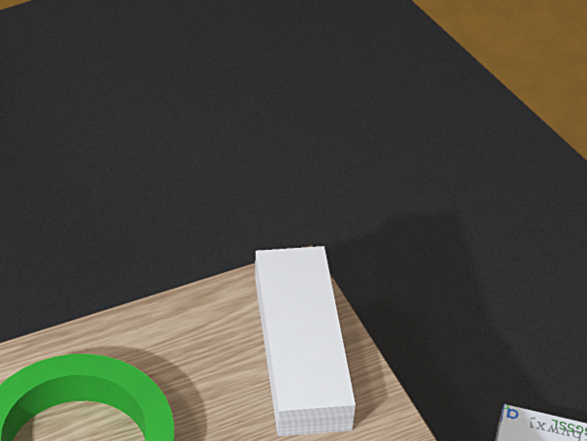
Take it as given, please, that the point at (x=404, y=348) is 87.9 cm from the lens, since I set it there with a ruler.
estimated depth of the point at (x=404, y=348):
87.9 cm.
